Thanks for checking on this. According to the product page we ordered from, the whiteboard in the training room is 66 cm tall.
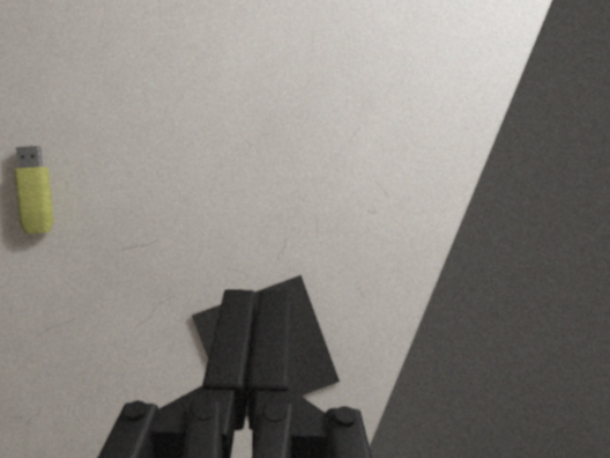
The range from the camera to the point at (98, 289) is 27.9 cm.
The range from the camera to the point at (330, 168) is 28.7 cm.
